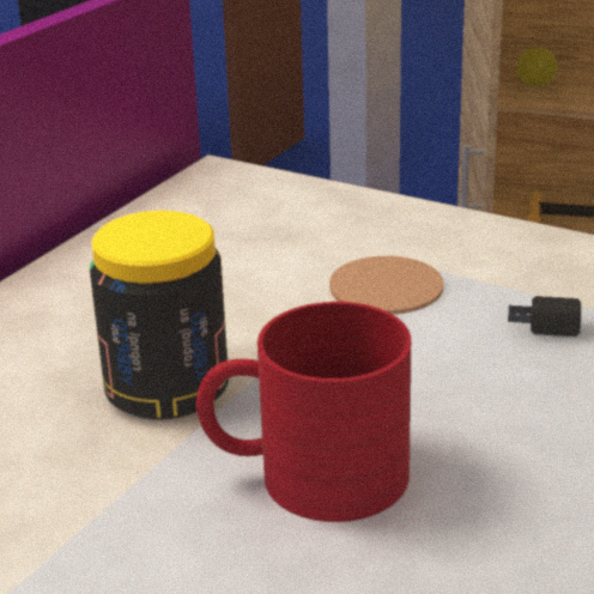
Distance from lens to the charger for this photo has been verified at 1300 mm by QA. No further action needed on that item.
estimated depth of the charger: 1300 mm
